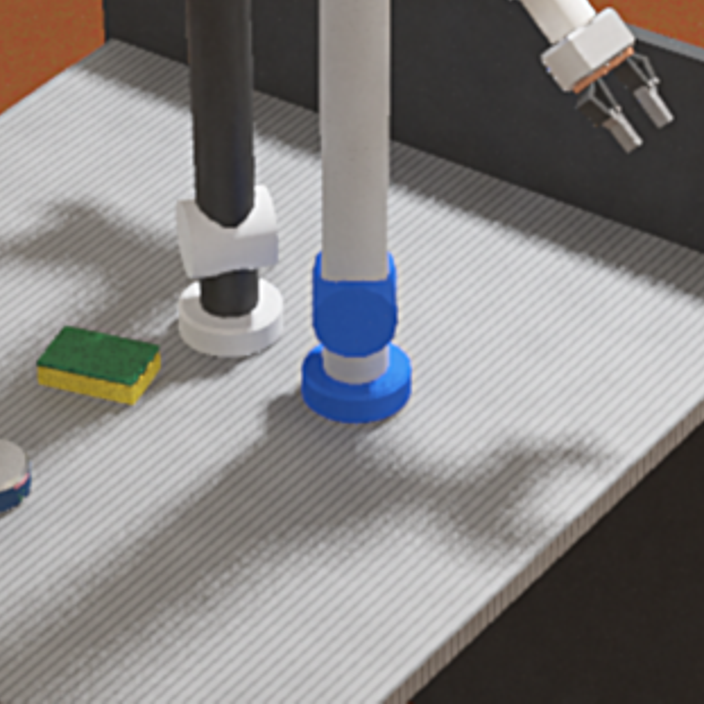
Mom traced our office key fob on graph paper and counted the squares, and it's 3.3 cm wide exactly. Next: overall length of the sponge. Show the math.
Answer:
Depth ≈ 380.6 cm
Endpoints: (43, 352), (152, 376)
Span in pixels = √((152 − 43)² + (376 − 352)²) = 112 px
Focal length ≈ 3840 px
Real span = depth × span in pixels / focal length = 380.6 × 112 / 3840 = 11.1 cm
